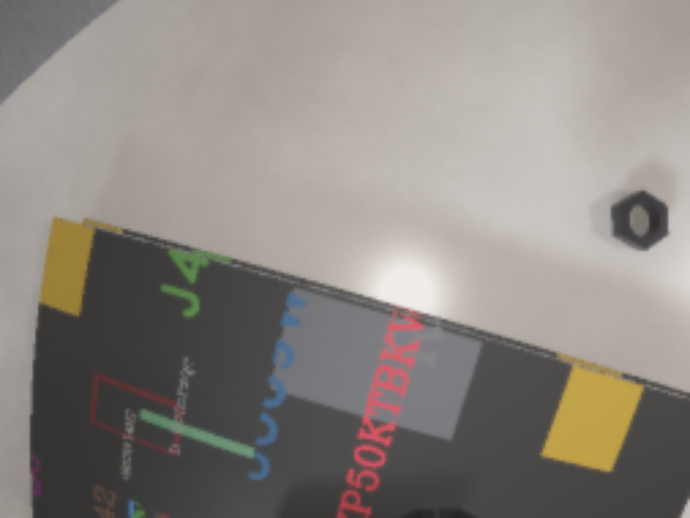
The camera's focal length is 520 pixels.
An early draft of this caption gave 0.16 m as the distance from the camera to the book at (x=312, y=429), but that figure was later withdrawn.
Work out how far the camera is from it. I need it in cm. 14.2 centimetres
